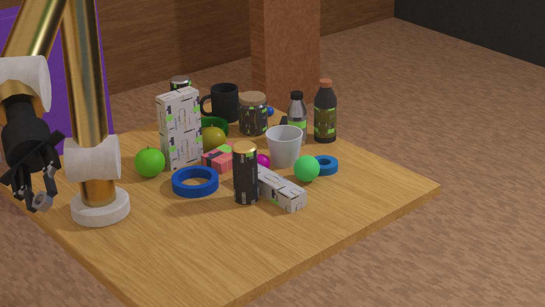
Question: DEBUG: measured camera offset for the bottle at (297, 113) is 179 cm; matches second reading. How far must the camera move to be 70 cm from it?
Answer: 109 cm

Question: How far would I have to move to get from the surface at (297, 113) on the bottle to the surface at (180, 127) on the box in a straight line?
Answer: 29 cm

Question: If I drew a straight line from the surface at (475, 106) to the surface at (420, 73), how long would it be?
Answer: 53 cm

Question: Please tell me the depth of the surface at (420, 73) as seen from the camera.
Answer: 445 cm

